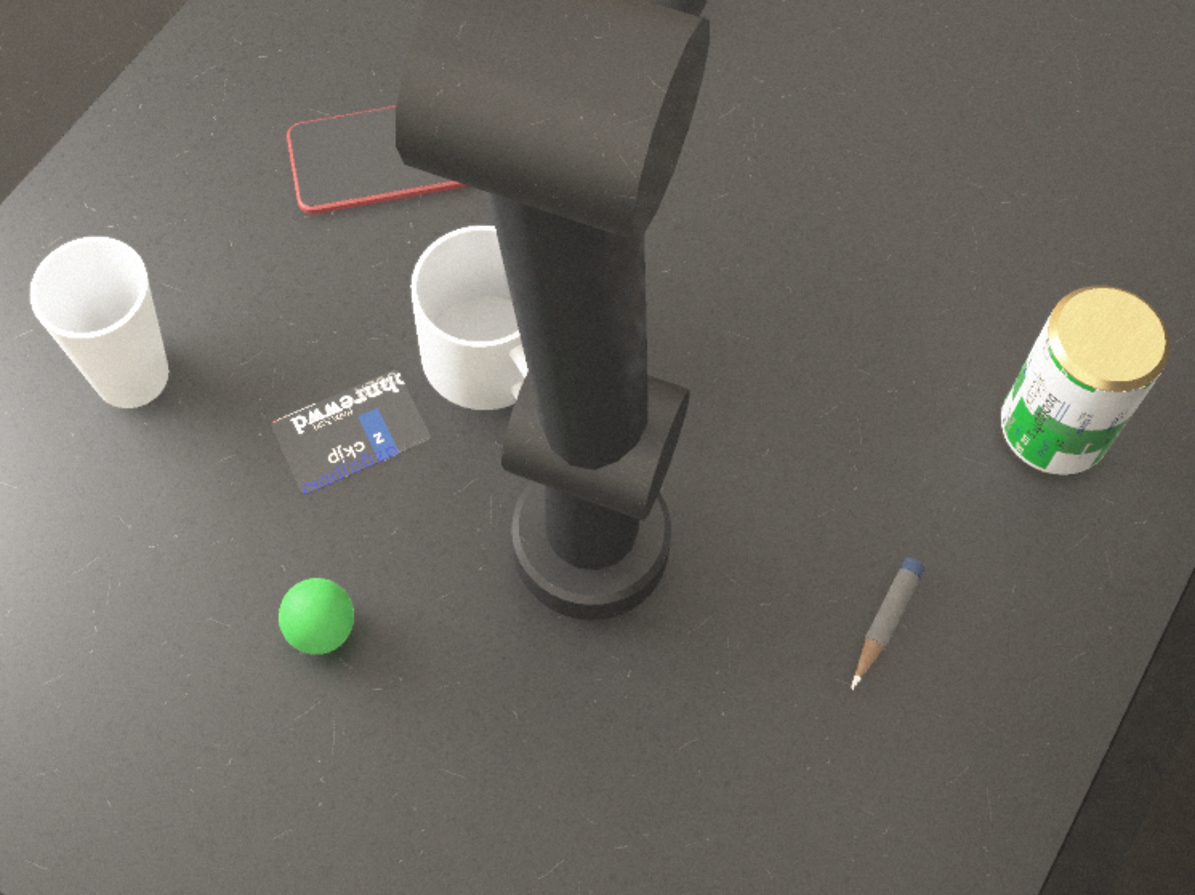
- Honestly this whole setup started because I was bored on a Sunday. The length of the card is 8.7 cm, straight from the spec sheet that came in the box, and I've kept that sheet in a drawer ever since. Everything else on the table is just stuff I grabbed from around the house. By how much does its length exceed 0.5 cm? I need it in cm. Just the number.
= 8.2
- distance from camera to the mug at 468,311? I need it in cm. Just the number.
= 111.6
